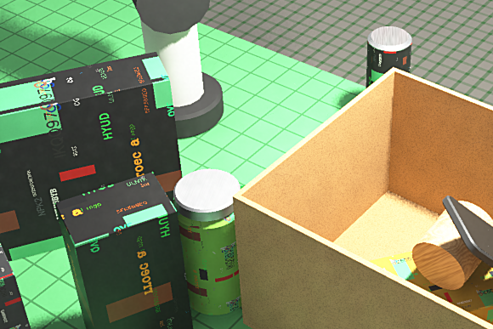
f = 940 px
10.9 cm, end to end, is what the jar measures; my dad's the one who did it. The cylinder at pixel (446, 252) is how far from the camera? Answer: 61.7 cm
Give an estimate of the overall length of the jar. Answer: 10.9 cm
